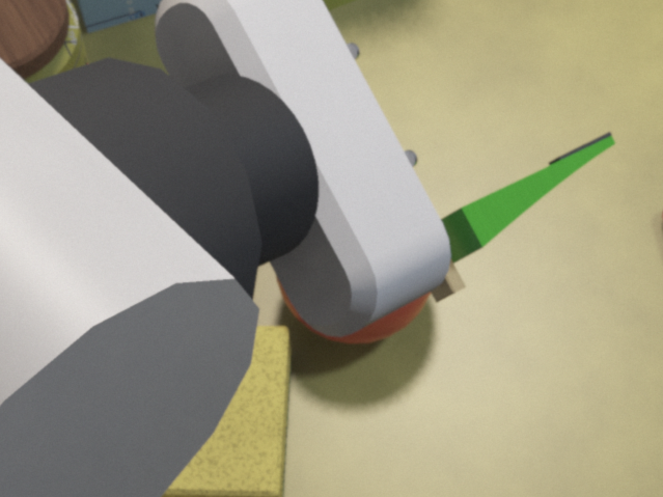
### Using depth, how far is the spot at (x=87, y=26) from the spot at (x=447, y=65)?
It comes to 19.3 cm.

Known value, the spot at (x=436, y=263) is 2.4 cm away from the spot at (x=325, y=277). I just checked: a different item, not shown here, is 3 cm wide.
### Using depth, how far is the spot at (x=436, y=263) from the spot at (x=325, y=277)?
I get 2.4 cm.

